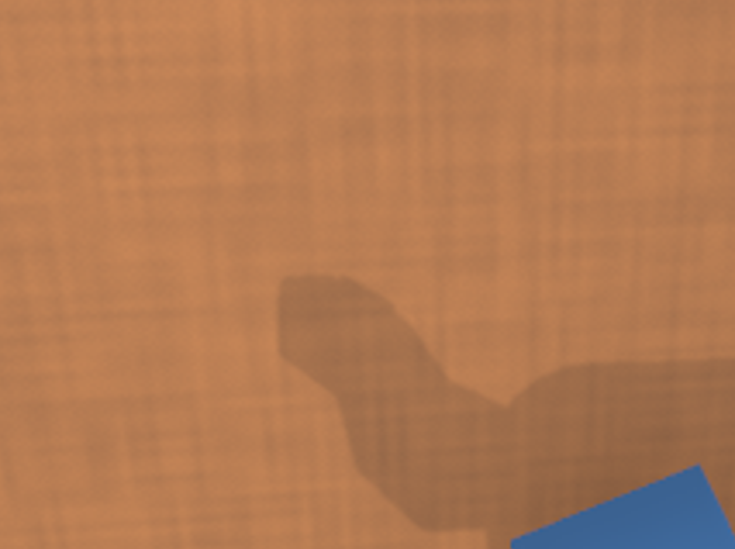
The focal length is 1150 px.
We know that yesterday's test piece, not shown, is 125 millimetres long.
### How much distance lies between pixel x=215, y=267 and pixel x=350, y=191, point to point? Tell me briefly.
Around 26 millimetres, point to point.

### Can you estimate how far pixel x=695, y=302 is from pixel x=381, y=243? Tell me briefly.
Somewhere around 56 millimetres.

